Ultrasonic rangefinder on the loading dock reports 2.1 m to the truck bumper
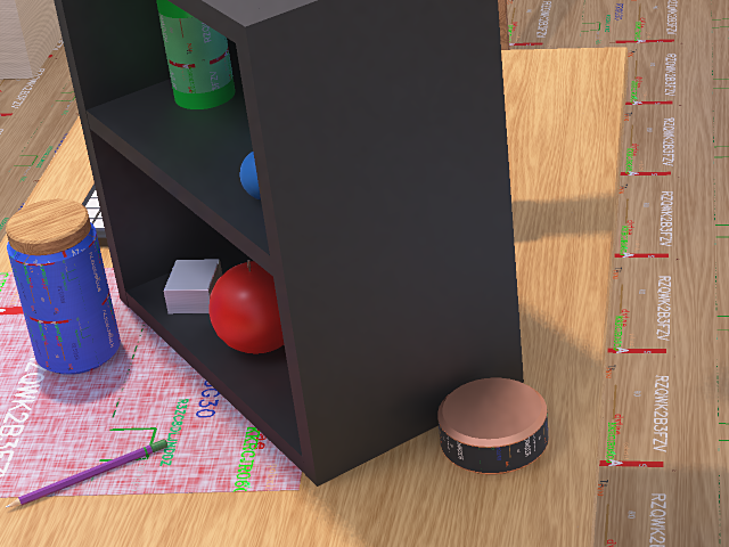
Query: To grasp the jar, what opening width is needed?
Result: 0.07 m.
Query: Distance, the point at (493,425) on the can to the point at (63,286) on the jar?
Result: 0.39 m.
